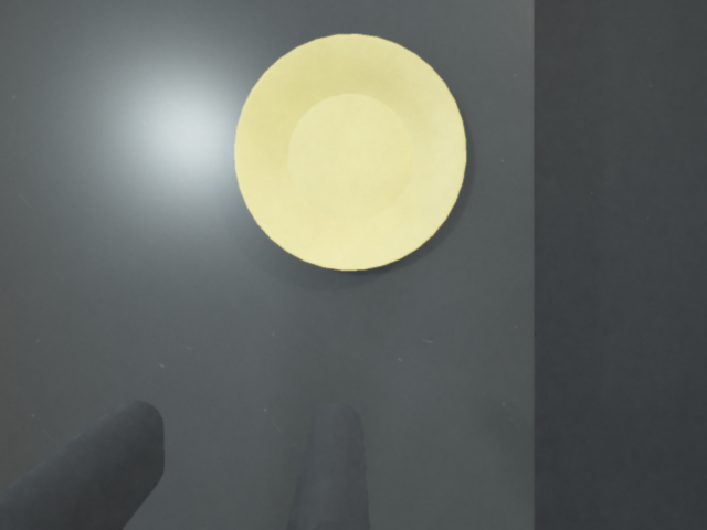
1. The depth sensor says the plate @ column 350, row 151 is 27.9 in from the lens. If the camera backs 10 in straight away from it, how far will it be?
37.9 in
